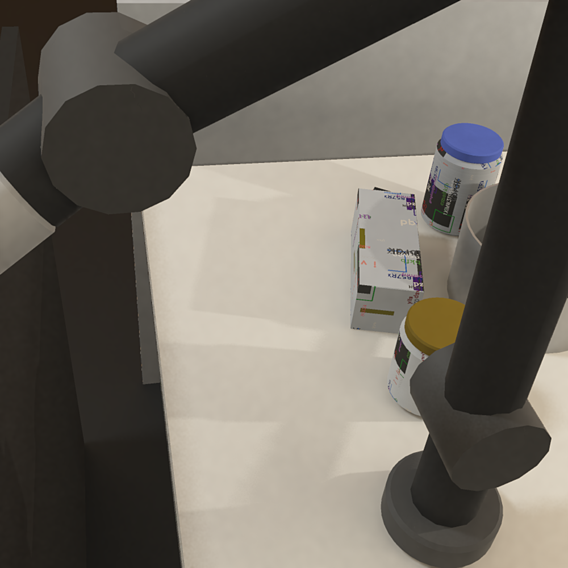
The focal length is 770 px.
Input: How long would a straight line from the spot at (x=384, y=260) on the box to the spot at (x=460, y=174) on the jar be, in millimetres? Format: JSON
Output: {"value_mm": 189}
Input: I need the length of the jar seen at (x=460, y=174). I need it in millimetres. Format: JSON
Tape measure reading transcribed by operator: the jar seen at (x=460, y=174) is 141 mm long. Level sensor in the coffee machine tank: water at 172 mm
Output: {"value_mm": 141}
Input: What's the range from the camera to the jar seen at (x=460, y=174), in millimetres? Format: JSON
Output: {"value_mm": 920}
